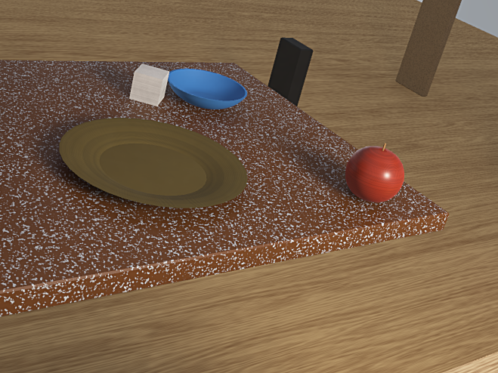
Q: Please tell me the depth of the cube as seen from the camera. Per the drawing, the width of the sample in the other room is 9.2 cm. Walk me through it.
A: Actual size ≈ 4.9 cm
Edges: (133, 80), (165, 89)
Apparent size = √((165 - 133)² + (89 - 80)²) = 33 px
Focal length ≈ 760 px
Depth = focal length × actual size / apparent size = 760 × 4.9 / 33 = 112.8 cm
